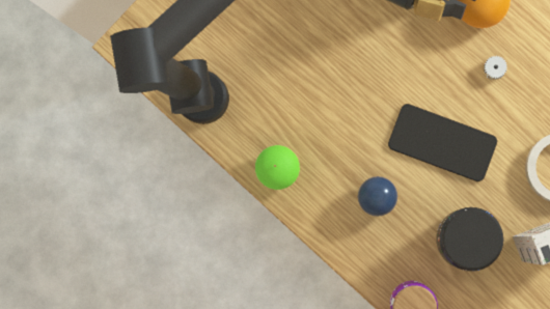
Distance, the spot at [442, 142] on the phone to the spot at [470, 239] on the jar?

0.17m

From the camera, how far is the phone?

1.48m

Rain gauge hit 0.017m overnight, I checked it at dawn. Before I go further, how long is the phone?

0.15m

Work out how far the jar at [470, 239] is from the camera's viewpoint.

1.38m

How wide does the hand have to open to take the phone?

0.07m

